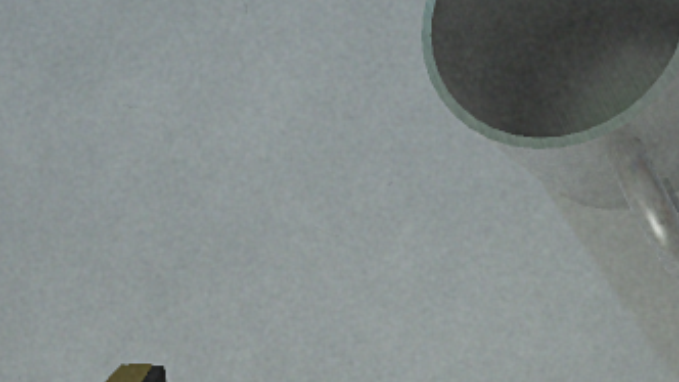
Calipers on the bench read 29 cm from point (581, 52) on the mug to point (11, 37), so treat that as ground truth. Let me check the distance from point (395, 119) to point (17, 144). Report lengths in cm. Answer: 19.9 cm
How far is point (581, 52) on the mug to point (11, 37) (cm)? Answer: 29 cm
